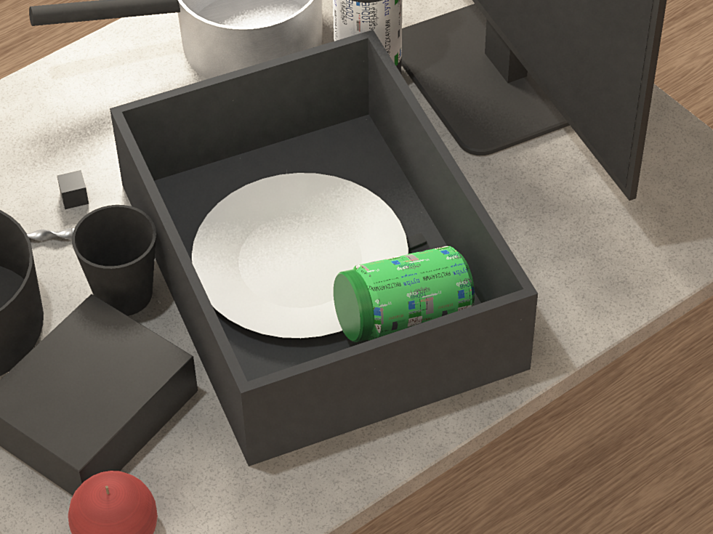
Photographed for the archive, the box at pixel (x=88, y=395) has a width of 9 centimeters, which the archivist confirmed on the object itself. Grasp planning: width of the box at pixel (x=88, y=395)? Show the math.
Physical size = 9.0 cm, as given
No estimate is needed, so the answer is 9.0 cm.
